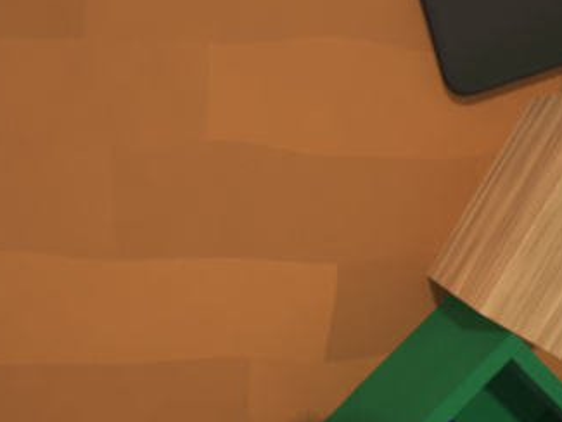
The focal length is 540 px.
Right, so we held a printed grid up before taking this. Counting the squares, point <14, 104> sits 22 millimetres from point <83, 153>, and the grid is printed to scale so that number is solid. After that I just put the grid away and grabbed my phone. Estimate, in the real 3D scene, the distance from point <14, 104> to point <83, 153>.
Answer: 22 millimetres
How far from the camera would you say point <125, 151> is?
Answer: Approximately 156 millimetres
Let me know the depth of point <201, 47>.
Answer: Approximately 153 millimetres
